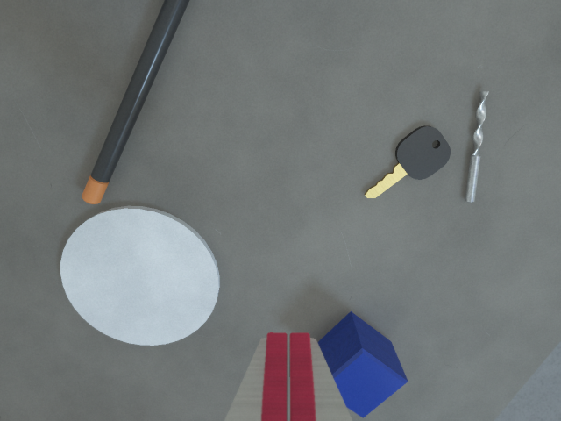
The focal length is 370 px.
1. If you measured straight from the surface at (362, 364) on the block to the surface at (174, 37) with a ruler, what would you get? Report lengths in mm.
178
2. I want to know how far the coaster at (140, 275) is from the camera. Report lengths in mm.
200
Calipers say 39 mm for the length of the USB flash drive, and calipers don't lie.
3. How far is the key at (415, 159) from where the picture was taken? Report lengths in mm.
179
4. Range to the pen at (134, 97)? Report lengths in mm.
163
